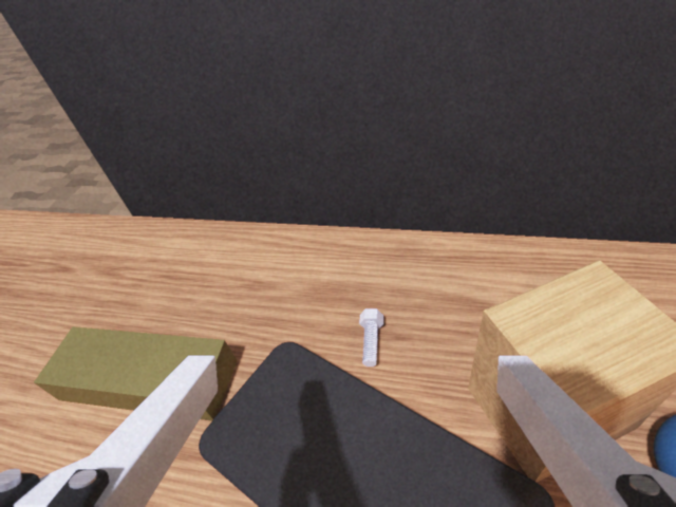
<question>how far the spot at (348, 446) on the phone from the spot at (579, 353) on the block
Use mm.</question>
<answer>114mm</answer>
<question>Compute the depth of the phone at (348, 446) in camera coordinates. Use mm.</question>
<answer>207mm</answer>
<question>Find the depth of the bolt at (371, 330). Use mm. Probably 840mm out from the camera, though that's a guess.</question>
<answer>249mm</answer>
